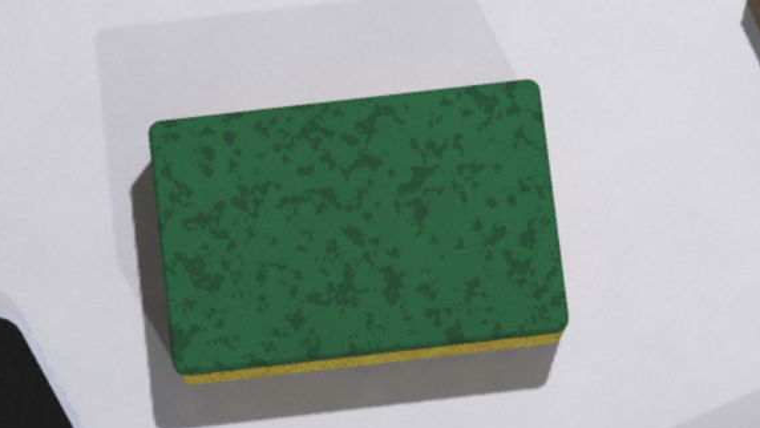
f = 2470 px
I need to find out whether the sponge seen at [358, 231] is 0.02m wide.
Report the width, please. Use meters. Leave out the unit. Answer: 0.07
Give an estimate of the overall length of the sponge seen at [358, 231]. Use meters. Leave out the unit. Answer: 0.11
